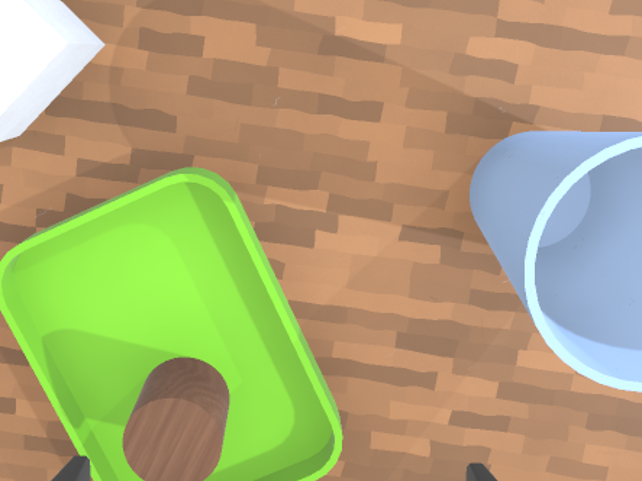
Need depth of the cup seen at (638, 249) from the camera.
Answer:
Its depth is about 0.282 metres.
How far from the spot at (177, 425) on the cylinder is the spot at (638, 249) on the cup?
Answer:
It's about 0.192 metres.
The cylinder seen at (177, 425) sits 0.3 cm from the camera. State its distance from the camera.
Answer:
0.3 cm can't be right. It looks like about 0.297 metres.
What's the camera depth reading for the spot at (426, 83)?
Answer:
Its depth is about 0.308 metres.
